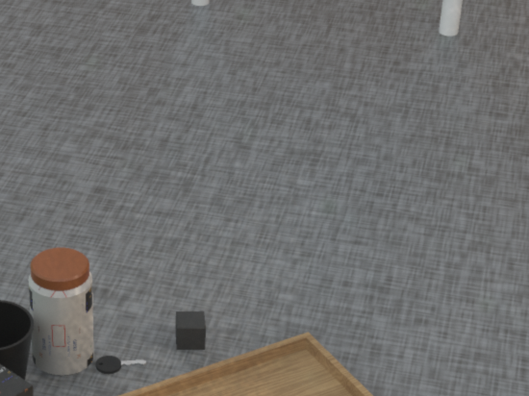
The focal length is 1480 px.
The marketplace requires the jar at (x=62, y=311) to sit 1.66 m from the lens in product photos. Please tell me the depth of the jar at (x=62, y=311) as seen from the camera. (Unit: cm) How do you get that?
Real size ≈ 13.4 cm
Opposite edges: (59, 248), (63, 375)
Apparent size = √((63 - 59)² + (375 - 248)²) = 127 px
Depth = focal length × real size / apparent size = 1480 × 13.4 / 127 = 156.2 cm
